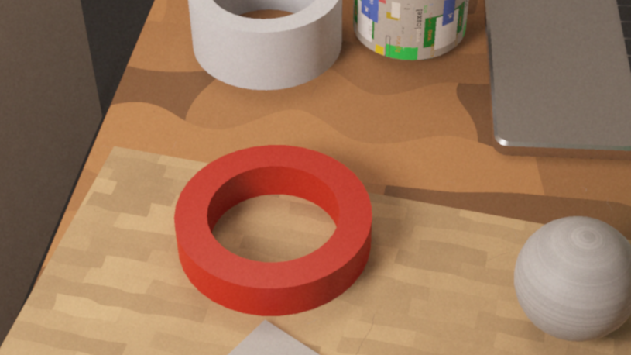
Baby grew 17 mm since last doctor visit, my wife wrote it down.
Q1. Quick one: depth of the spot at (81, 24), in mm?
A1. About 1636 mm.

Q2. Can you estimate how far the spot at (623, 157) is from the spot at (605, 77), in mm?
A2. About 69 mm.

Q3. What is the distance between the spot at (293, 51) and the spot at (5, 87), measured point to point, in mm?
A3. About 724 mm.

